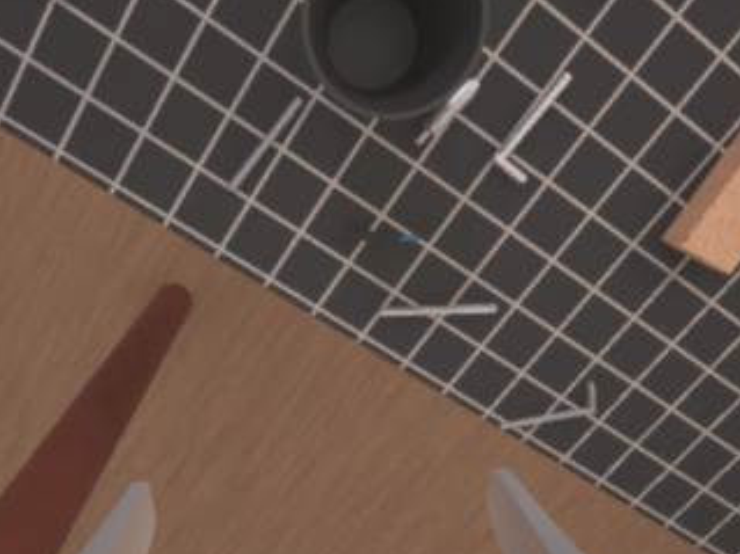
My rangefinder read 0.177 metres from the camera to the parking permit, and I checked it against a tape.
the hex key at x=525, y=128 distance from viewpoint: 0.351 metres
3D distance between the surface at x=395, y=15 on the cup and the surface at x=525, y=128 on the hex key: 0.106 metres
